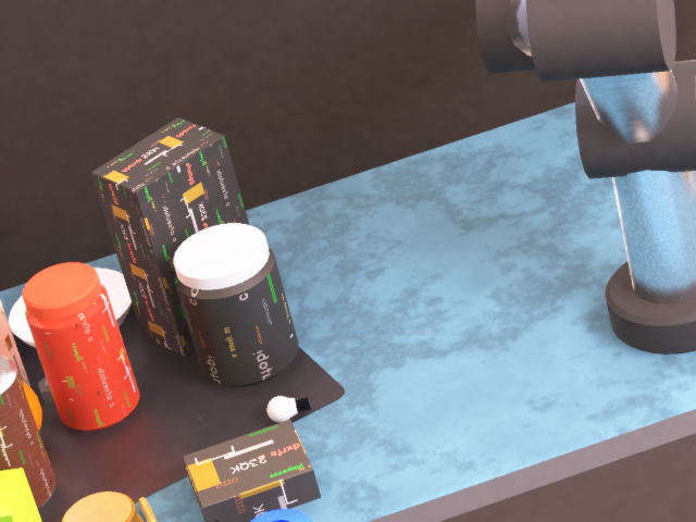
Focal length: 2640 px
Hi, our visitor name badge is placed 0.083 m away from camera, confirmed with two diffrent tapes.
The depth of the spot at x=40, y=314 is 2.12 m.
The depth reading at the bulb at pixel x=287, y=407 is 2.12 m.
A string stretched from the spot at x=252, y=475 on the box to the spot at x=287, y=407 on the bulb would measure 0.1 m.
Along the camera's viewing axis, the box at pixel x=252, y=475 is 2.04 m out.
